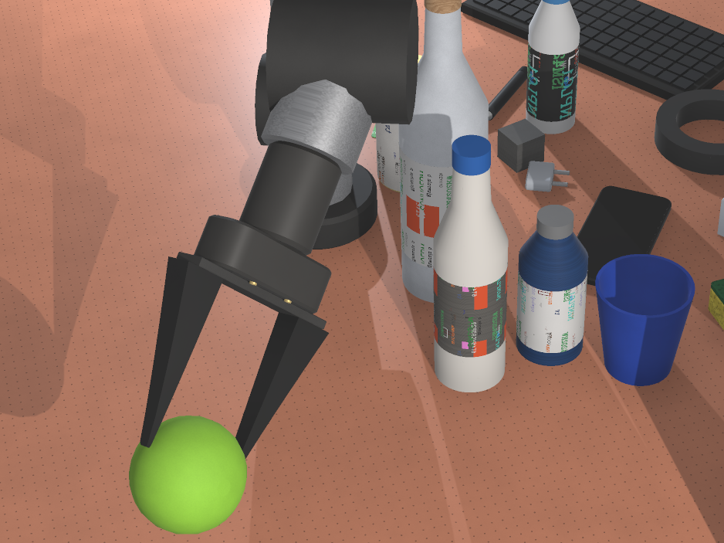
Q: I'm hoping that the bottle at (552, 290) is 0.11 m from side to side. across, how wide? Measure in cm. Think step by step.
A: Distance from the camera ≈ 139.2 cm
Opposite edges: (518, 283), (586, 287)
Apparent size = √((586 - 518)² + (287 - 283)²) = 68 px
Focal length ≈ 1690 px
Physical size = distance from the camera × apparent size / focal length = 139.2 × 68 / 1690 = 5.6 cm
